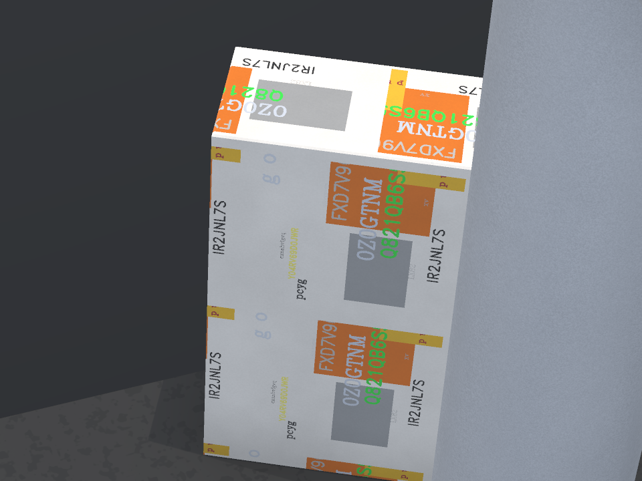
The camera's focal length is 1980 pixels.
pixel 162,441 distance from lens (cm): 93.4
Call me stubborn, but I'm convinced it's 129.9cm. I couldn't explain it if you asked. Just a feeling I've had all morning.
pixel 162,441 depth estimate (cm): 93.4
